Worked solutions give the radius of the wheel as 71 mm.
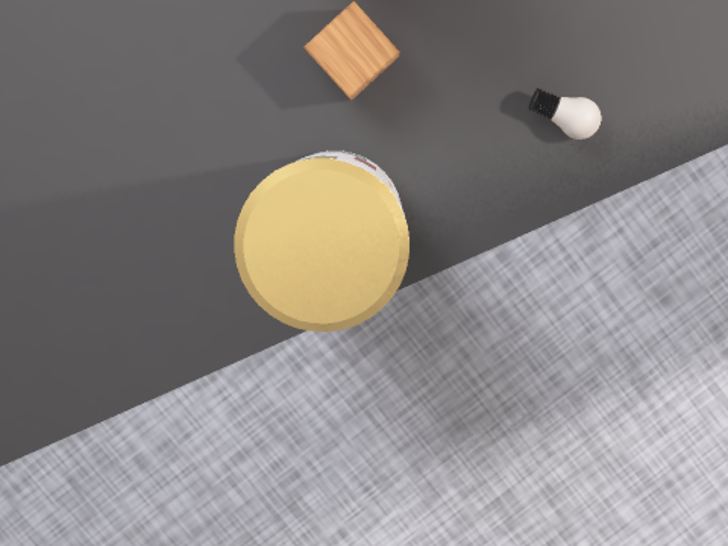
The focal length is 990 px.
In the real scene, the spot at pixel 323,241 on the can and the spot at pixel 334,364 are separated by 145 mm, point to point.
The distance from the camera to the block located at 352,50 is 448 mm.
